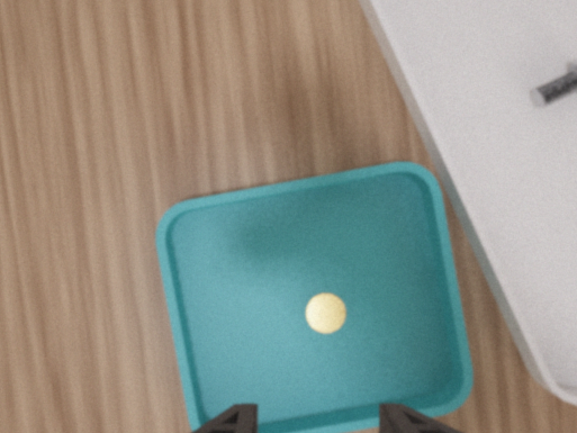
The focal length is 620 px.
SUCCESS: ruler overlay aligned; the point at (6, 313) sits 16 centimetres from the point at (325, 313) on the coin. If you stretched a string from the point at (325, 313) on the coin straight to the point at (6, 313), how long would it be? It comes to 16 centimetres.
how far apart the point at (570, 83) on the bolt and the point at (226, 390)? Straight line: 22.2 centimetres.
